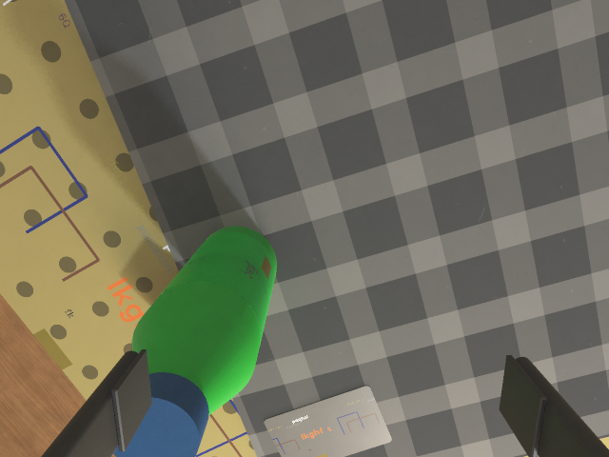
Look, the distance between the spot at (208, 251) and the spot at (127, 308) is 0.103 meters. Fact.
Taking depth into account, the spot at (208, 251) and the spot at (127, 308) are 0.103 meters apart.
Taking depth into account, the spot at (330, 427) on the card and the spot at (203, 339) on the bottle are 0.188 meters apart.
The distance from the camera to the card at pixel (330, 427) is 0.297 meters.
